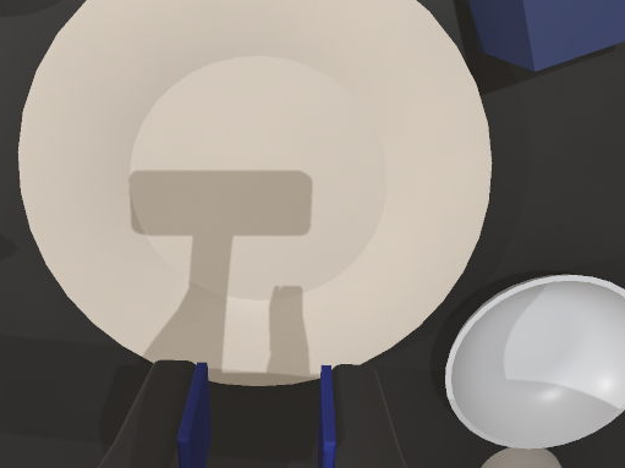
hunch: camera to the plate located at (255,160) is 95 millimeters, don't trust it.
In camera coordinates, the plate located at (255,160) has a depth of 264 millimeters.
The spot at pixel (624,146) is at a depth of 275 millimeters.
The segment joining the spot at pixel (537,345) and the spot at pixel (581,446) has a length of 85 millimeters.
